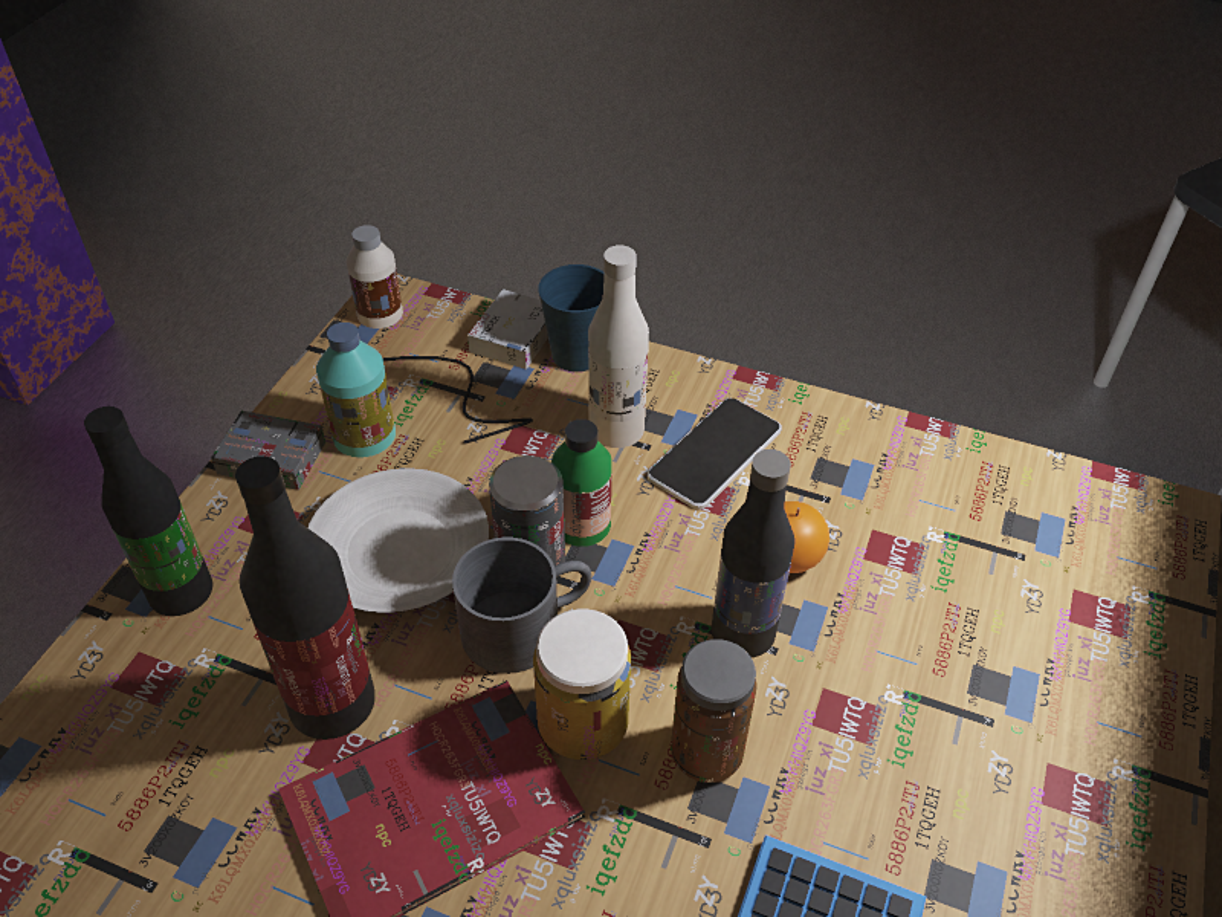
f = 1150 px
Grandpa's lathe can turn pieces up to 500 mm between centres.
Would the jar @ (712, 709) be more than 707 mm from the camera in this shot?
yep

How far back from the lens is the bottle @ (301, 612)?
about 850 mm

